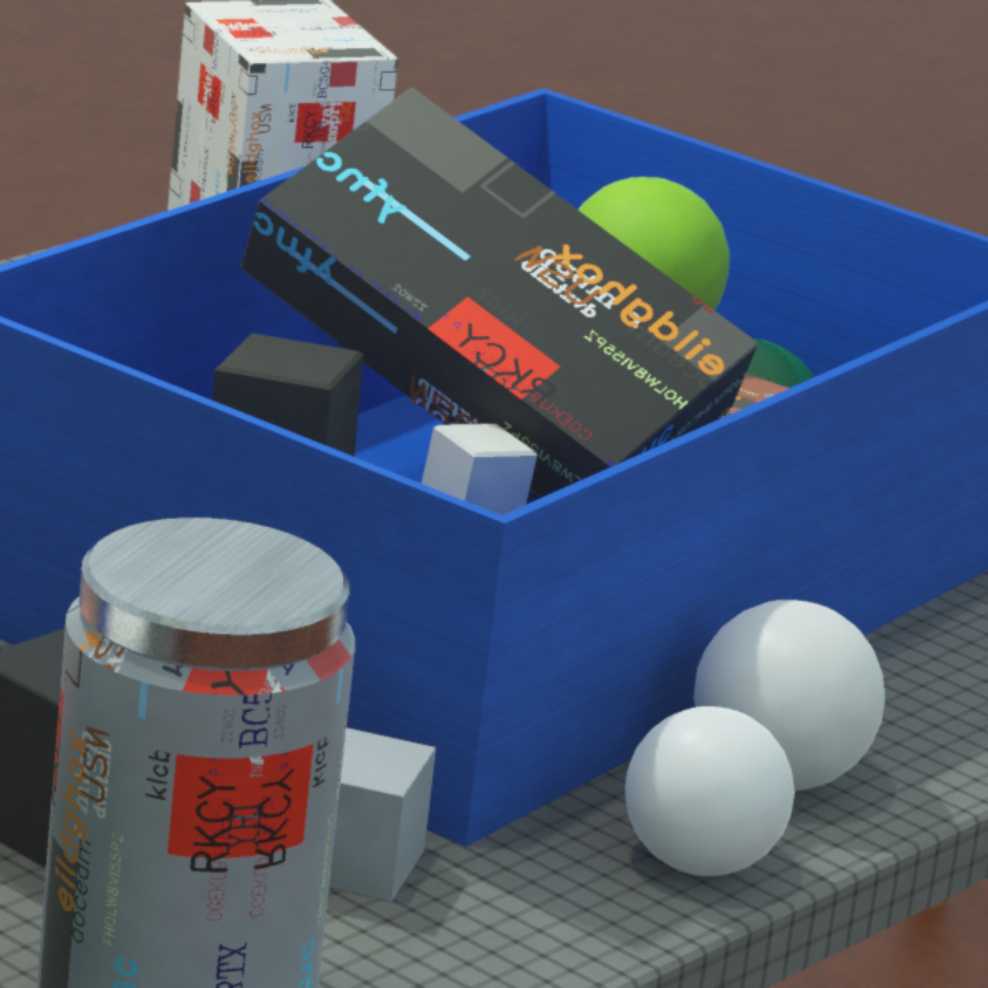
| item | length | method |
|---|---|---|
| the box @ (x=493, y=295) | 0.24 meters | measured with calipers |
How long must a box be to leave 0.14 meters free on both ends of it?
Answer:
It works out to 0.52 meters.
